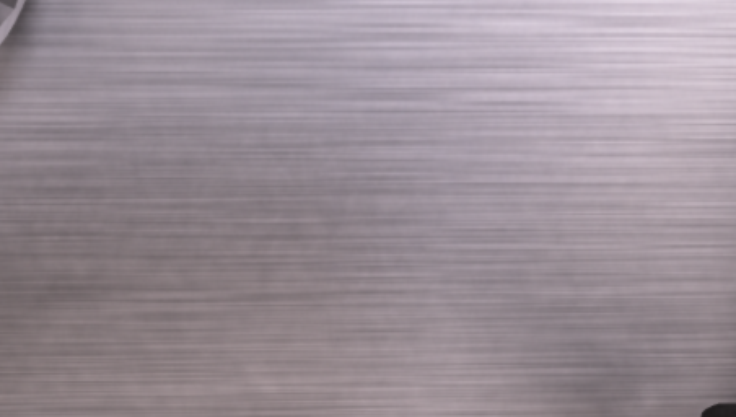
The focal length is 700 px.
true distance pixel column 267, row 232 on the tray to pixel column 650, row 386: 5.4 cm
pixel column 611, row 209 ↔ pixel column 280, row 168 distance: 3.9 cm
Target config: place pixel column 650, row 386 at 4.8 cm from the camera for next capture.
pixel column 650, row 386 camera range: 9.6 cm
